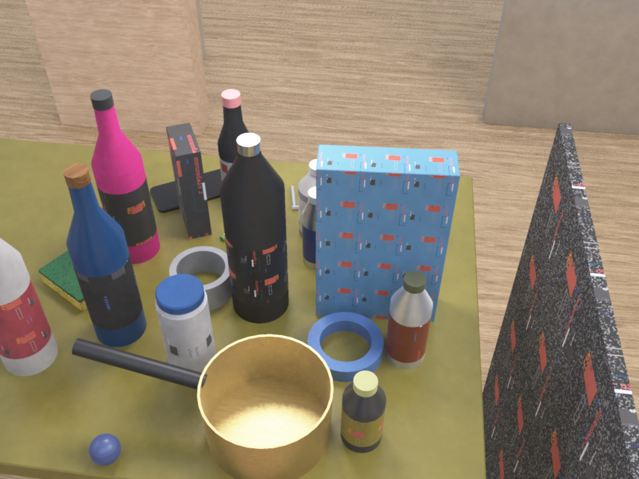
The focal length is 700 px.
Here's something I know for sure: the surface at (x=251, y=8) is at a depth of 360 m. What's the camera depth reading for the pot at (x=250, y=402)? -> 97.3 centimeters.
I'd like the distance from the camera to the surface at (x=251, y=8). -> 360 m can't be right. It looks like about 364.3 centimeters.
